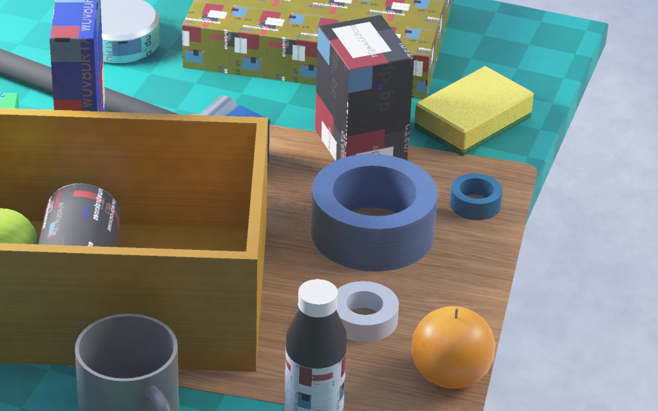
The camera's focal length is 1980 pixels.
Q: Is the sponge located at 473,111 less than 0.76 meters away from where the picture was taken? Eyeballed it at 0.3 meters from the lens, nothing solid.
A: no
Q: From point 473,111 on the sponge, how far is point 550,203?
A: approx. 1.13 meters
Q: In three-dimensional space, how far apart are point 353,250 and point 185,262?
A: approx. 0.22 meters
